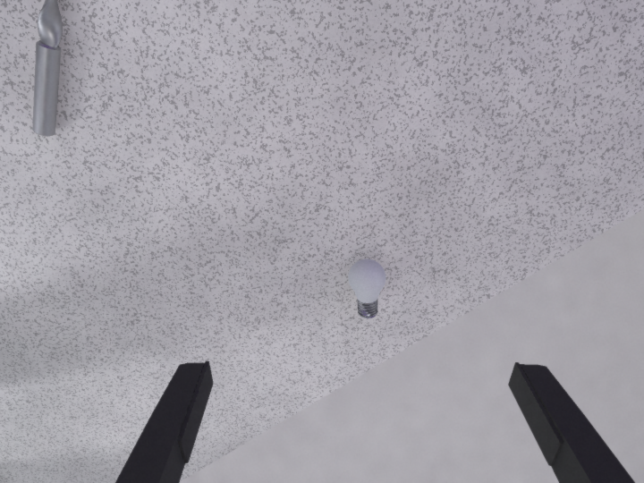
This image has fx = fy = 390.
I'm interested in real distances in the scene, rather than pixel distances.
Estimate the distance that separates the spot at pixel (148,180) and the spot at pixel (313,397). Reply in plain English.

7.3 inches or so.

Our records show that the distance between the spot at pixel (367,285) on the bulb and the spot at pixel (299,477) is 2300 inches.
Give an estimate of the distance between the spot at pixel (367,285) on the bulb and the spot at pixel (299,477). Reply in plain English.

I think there's been a mix-up: it looks like 60.4 inches, not 2300 inches.

